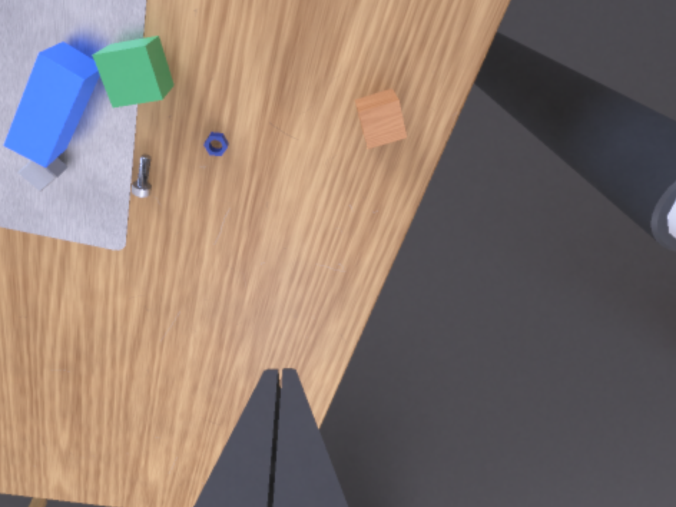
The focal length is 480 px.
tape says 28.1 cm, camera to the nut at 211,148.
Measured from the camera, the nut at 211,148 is 28.1 cm away.
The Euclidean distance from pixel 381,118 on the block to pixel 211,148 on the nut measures 10.4 cm.
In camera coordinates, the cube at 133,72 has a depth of 23 cm.
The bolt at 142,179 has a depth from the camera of 28.5 cm.
